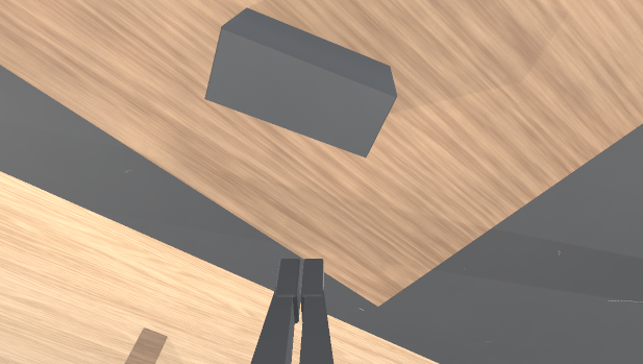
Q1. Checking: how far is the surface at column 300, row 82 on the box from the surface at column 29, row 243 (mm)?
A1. 1877 mm

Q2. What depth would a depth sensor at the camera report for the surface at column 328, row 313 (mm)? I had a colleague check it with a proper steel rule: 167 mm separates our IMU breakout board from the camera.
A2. 385 mm

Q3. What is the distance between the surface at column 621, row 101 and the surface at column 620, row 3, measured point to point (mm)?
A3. 64 mm

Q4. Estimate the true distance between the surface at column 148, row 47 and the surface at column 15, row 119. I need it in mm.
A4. 125 mm

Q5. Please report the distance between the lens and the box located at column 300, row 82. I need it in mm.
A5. 200 mm

